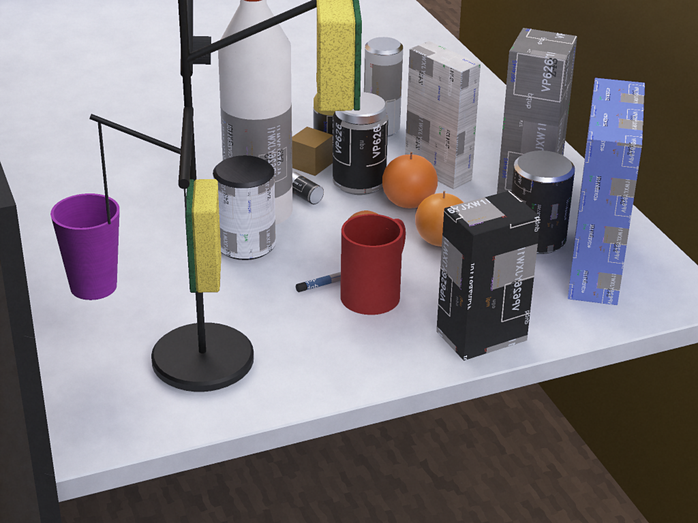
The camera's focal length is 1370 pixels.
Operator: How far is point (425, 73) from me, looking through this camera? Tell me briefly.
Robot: Looks like 1.78 m.
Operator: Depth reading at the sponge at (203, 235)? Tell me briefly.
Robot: About 1.24 m from the camera.
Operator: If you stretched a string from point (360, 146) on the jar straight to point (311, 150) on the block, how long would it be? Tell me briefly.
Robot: Looks like 0.09 m.
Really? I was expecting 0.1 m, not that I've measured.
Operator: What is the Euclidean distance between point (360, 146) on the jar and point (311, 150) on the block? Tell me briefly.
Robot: Just about 0.09 m.
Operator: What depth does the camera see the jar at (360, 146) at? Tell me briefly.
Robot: I'd estimate 1.77 m.
